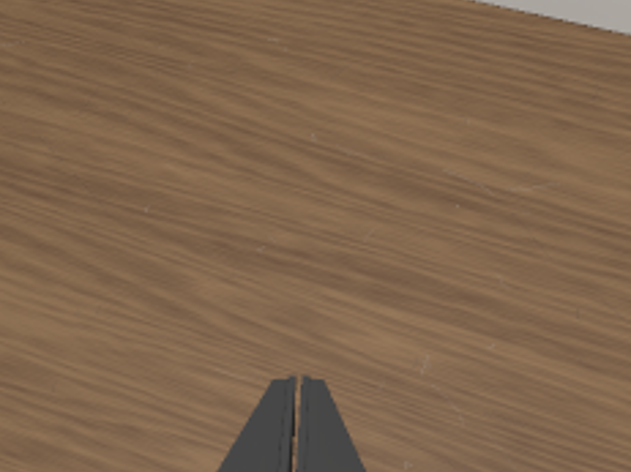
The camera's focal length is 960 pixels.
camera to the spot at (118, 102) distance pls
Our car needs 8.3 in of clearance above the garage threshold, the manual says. 19.1 in, roughly.
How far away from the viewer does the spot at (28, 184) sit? Roughly 19 in.
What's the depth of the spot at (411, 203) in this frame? It's 17.4 in away.
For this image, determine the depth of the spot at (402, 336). Looks like 16.8 in.
